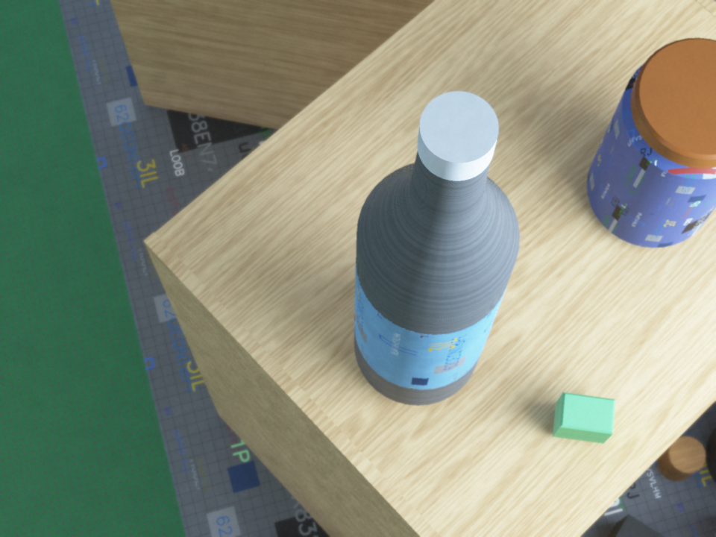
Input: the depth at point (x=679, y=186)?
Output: Approx. 27.1 inches.
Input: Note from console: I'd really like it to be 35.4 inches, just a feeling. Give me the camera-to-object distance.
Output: Approx. 27.1 inches.
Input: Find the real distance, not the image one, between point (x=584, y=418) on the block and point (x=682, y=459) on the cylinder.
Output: Approx. 20 inches.
